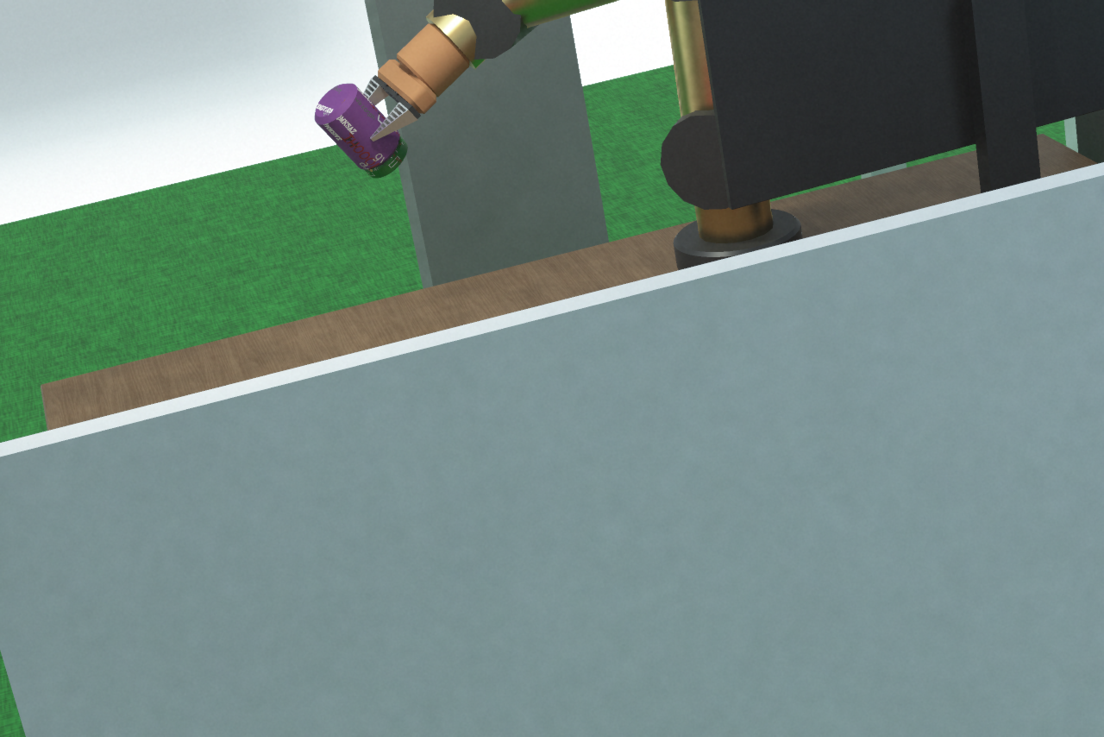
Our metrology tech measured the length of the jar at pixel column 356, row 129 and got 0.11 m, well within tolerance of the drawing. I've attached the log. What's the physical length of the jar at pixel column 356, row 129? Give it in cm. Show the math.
True size = 11.0 cm, as given
No estimate is needed, so the answer is 11.0 cm.
